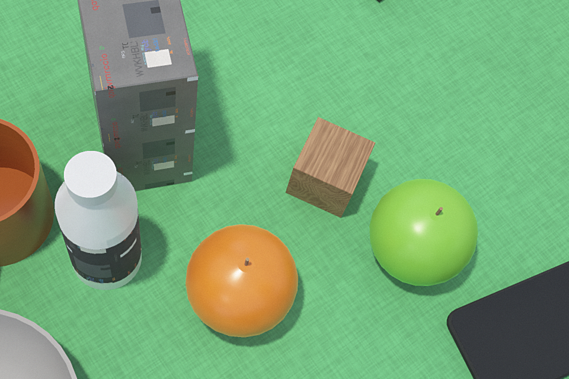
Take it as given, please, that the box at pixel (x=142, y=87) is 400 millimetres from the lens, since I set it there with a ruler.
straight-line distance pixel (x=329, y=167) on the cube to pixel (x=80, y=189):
158 millimetres
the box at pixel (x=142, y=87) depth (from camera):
400 millimetres
